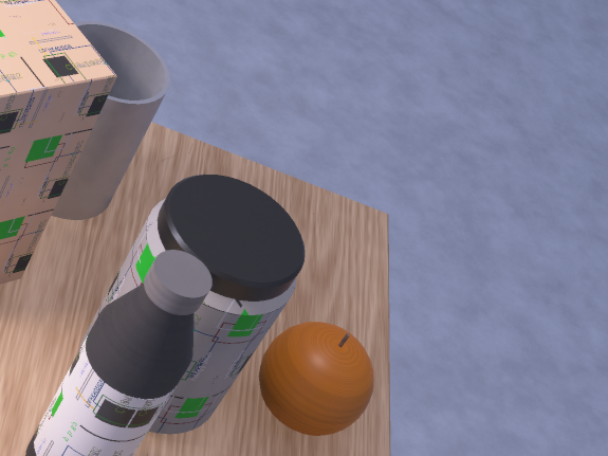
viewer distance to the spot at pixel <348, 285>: 101cm
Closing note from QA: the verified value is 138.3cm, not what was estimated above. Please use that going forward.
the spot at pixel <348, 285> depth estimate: 138.3cm
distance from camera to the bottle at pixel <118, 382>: 97.7cm
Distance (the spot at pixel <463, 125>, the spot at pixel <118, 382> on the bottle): 241.5cm
